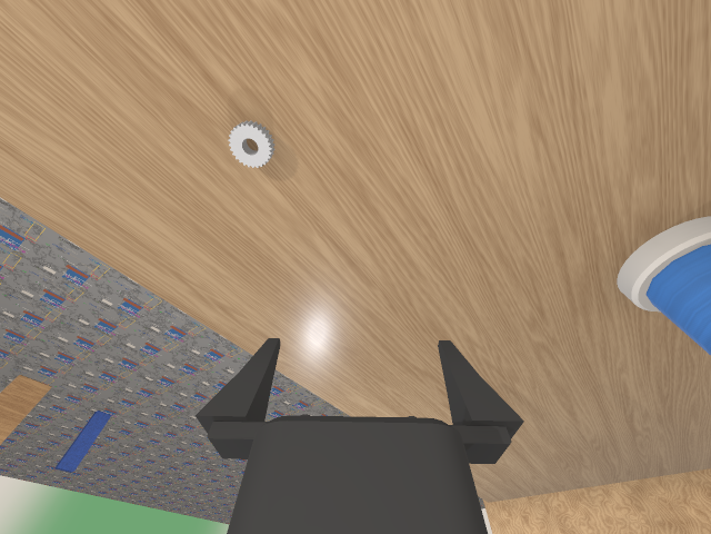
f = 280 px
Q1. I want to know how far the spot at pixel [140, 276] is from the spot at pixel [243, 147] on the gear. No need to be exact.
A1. about 17 cm

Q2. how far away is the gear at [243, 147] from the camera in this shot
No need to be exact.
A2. about 18 cm

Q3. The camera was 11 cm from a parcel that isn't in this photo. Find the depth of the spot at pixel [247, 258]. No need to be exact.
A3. about 24 cm

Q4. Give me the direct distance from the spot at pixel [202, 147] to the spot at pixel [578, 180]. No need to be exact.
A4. about 26 cm

